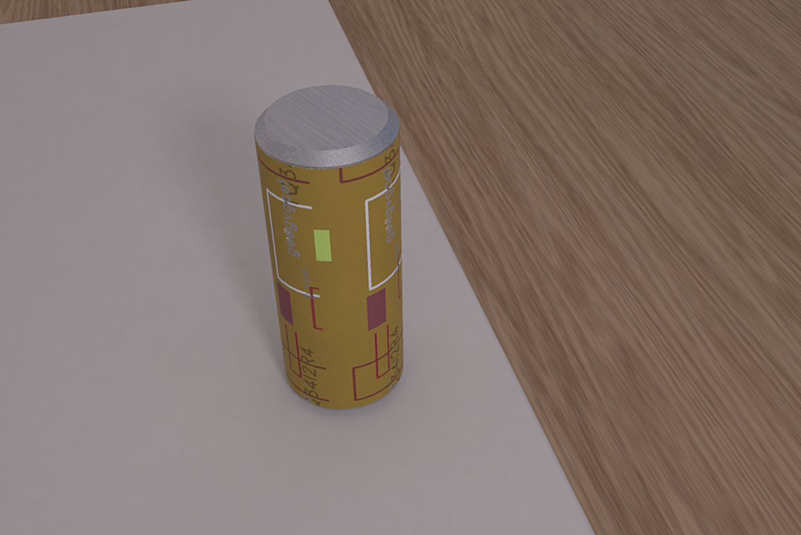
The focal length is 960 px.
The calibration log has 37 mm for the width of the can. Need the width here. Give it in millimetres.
37 mm.
